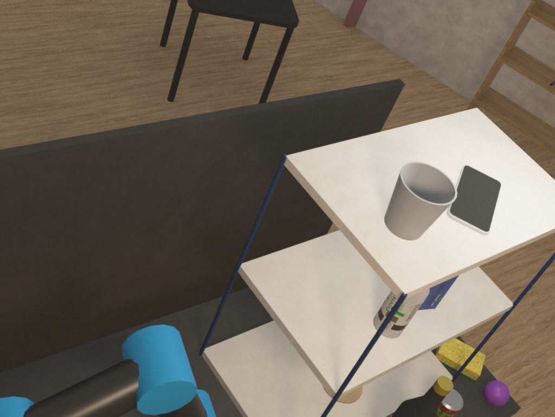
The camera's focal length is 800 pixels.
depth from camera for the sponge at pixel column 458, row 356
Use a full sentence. The distance from the camera to the sponge at pixel column 458, row 356 is 71.9 inches.
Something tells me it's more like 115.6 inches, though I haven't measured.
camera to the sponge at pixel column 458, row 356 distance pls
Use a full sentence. Along the camera's viewing axis, the sponge at pixel column 458, row 356 is 71.9 inches out.
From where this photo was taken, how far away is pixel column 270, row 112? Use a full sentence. The camera sees pixel column 270, row 112 at a depth of 65.4 inches.
